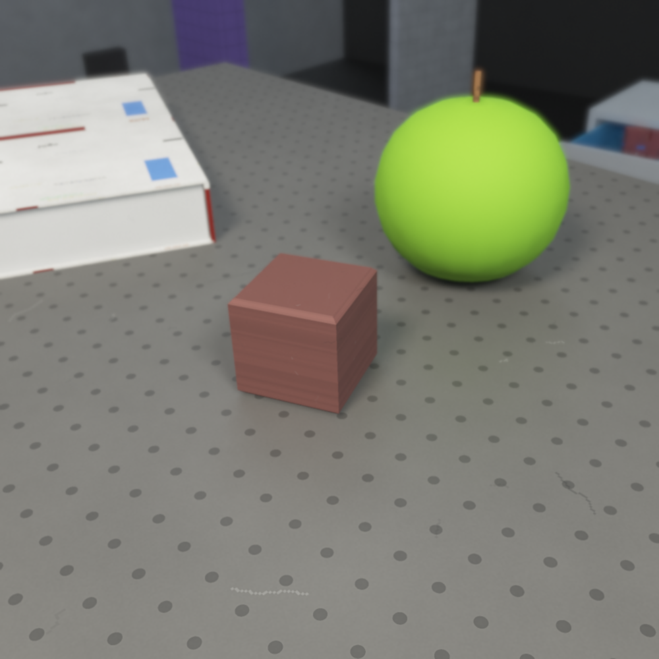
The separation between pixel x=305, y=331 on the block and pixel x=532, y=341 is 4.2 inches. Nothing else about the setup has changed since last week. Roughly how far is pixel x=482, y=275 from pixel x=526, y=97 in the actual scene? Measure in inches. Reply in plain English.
Going straight from pixel x=482, y=275 to pixel x=526, y=97 covers 177 inches.
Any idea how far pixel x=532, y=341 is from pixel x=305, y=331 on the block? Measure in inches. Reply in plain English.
In the real scene, pixel x=305, y=331 on the block and pixel x=532, y=341 are separated by 4.2 inches, point to point.
